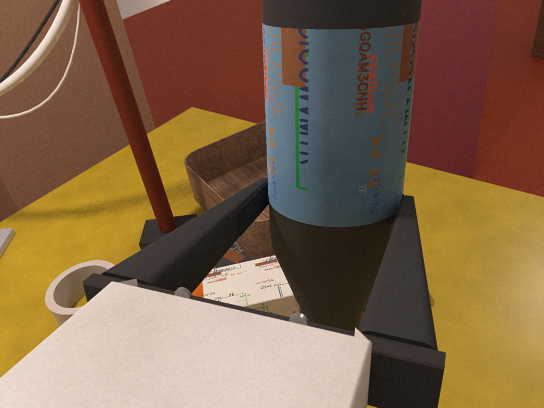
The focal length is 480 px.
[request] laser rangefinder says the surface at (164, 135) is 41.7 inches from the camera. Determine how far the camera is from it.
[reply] 41.7 inches.
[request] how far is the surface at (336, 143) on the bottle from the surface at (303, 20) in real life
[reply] 1.7 inches.
